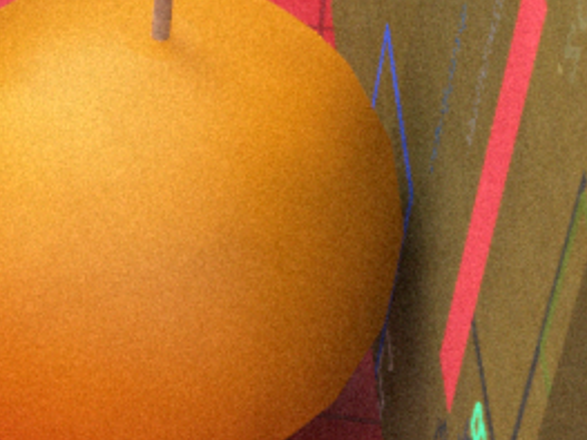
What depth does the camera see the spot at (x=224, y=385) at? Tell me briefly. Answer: 0.295 metres.
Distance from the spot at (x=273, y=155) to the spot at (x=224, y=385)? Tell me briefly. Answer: Just about 0.031 metres.
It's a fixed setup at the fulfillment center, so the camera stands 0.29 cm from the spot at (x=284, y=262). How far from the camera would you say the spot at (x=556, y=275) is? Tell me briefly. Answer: Approximately 0.239 metres.
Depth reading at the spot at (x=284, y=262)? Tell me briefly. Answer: Roughly 0.293 metres. The 0.29 cm figure must have the wrong number or unit.
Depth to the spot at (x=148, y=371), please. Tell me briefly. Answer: The spot at (x=148, y=371) sits about 0.292 metres away.
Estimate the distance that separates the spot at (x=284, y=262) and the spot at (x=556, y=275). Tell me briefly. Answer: Around 0.061 metres, point to point.
